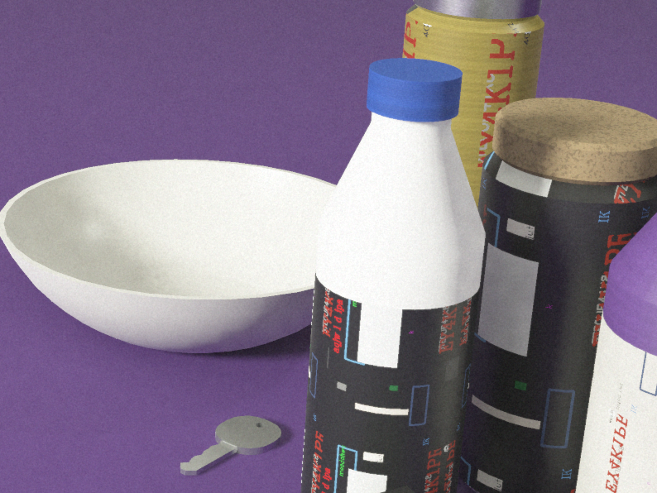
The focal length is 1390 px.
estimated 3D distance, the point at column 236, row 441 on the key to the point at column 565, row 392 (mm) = 140
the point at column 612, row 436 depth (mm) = 462
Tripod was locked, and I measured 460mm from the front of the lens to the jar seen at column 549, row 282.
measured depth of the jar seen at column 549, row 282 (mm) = 460
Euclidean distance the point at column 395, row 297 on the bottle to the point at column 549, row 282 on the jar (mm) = 70
